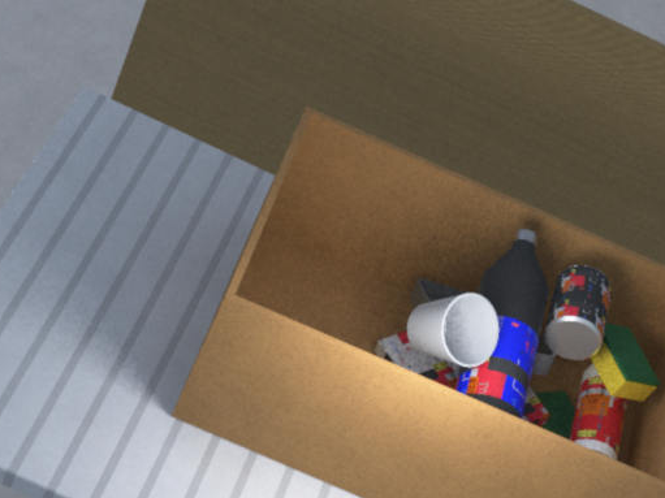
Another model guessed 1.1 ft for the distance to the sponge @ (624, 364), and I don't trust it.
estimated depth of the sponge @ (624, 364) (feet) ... 7.9
